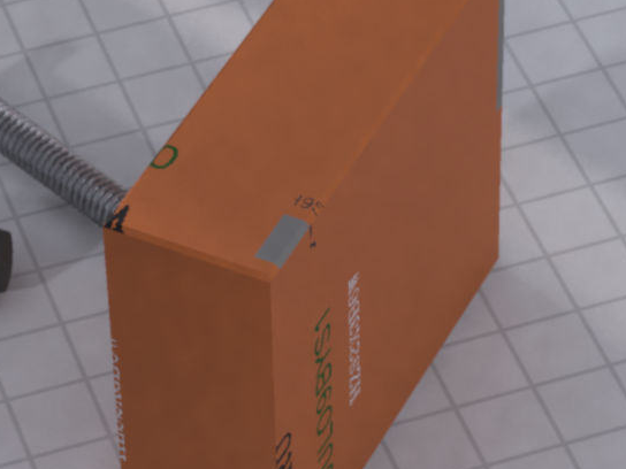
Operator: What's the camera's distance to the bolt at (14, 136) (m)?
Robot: 0.652 m.
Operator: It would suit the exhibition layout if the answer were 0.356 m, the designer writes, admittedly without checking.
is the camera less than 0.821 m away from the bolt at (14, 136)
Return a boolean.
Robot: True
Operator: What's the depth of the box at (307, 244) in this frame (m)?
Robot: 0.55 m.
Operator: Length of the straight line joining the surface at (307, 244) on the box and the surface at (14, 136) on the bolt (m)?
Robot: 0.115 m.
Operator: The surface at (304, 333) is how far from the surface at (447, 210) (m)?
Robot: 0.054 m.
